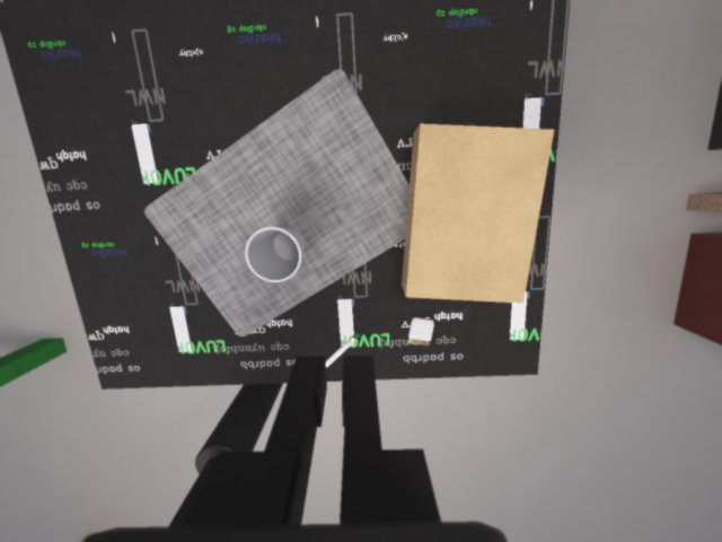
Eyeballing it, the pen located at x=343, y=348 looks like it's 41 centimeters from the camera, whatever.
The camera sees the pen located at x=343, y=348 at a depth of 53 centimeters.
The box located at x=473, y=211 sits 42 centimeters from the camera.
